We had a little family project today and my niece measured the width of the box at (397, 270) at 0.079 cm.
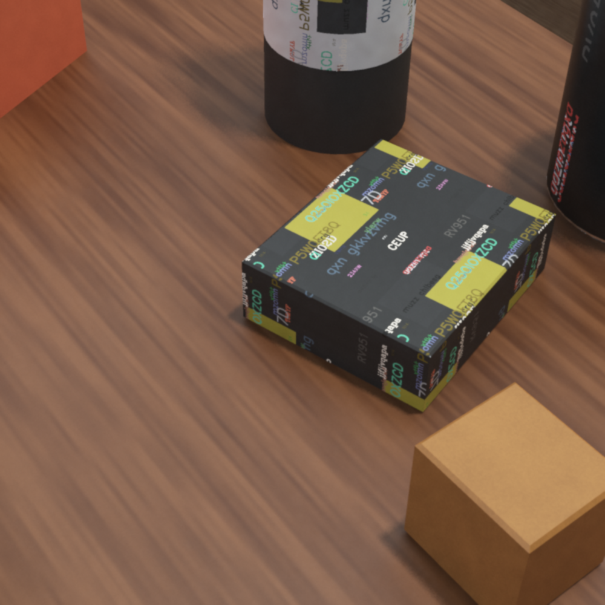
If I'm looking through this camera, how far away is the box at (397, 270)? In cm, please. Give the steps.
0.079 cm can't be right, so I'll go by the picture.
Real size ~ 7.9 cm
Endpoints: (298, 211), (500, 319)
Size in the image = sqrt((500 - 298)**2 + (319 - 211)**2) = 229 px
Focal length ~ 1190 px
Distance = focal length * real size / size in the image = 1190 * 7.9 / 229 = 41.1 cm
